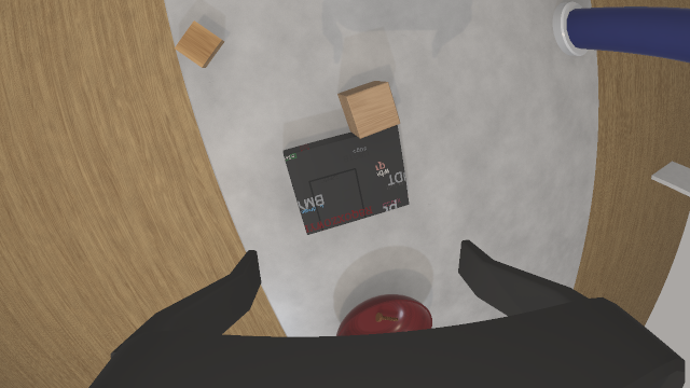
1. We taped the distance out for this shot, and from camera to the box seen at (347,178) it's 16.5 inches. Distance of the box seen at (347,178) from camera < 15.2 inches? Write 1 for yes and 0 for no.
0
